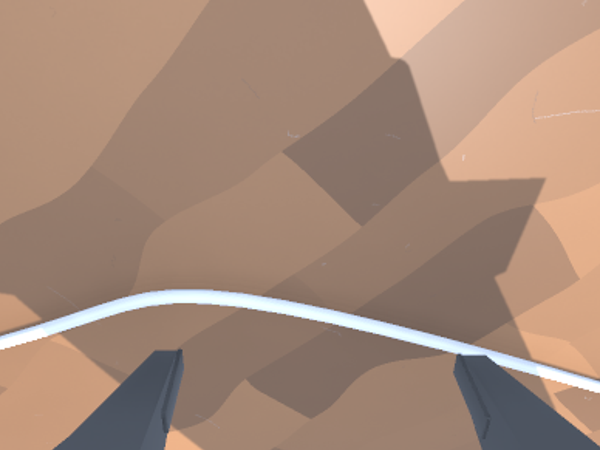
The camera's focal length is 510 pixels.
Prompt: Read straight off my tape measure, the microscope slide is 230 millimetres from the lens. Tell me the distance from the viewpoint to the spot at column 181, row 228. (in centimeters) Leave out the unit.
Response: 12.8

